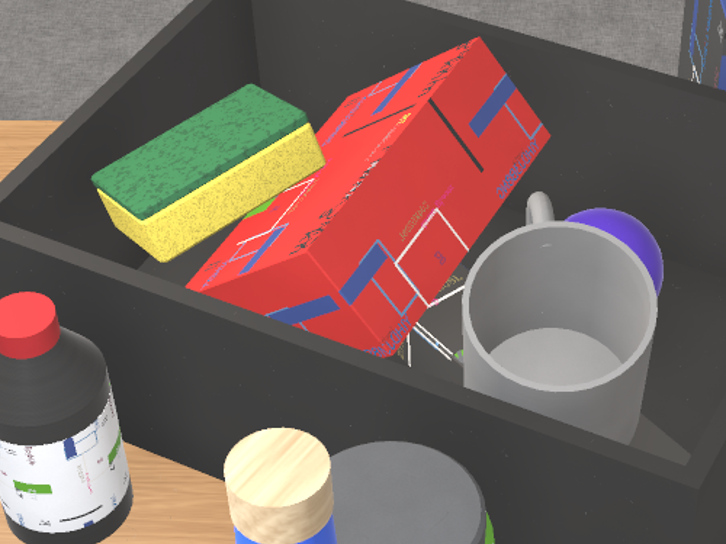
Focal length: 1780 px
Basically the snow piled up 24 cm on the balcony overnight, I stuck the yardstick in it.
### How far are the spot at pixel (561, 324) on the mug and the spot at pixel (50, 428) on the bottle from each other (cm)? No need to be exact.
Around 25 cm.

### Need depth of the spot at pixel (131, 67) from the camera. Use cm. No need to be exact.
It's 96 cm away.

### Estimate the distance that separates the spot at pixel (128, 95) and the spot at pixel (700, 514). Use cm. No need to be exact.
Estimated: 39 cm.

